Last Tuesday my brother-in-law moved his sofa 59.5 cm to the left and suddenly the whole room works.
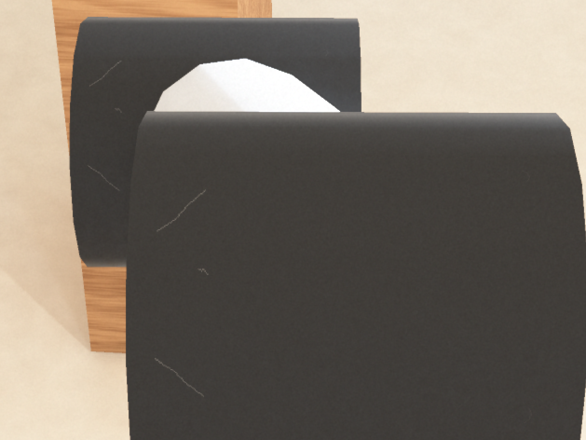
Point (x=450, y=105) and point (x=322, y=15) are 38.3 cm apart.
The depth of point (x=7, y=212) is 260.6 cm.
